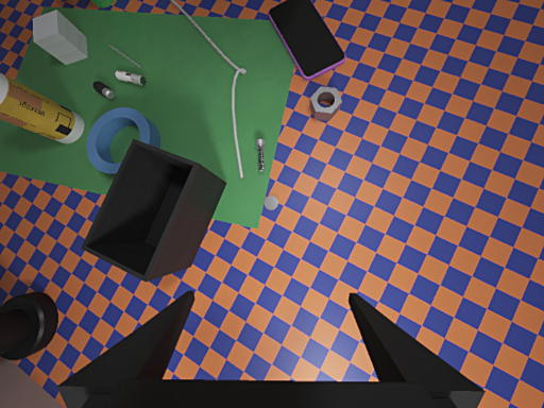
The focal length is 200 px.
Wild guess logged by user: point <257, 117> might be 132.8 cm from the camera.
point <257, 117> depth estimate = 30.9 cm.
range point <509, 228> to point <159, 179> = 46.3 cm.
